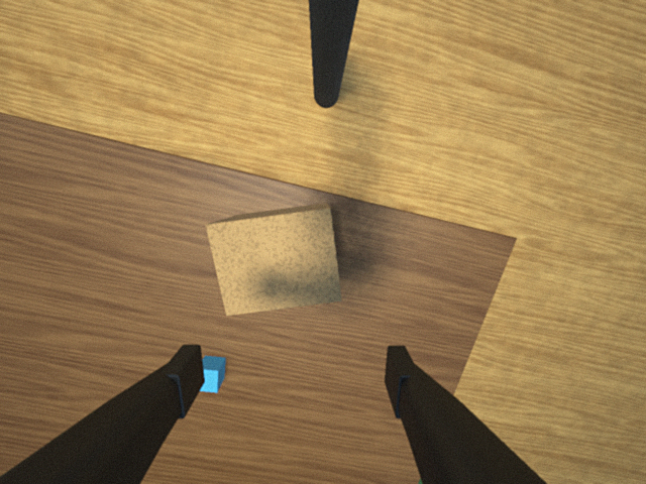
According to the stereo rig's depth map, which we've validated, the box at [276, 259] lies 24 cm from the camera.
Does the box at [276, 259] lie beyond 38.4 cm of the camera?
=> Nope.
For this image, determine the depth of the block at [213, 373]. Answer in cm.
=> 34.1 cm.
